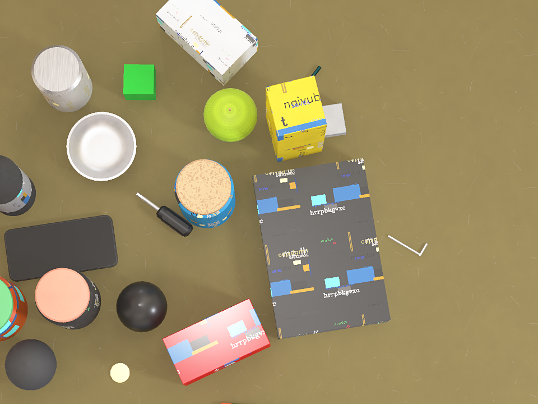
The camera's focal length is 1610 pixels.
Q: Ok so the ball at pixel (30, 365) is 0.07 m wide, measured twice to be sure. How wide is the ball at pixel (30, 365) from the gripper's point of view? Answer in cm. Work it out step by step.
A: Actual size ≈ 7.0 cm (your figure)
No estimate is needed, so the answer is 7.0 cm.
